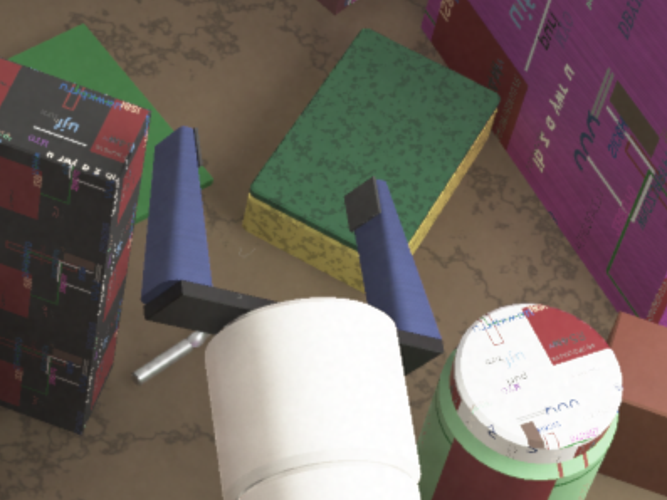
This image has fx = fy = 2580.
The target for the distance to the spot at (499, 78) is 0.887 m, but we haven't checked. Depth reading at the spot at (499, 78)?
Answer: 1.185 m.
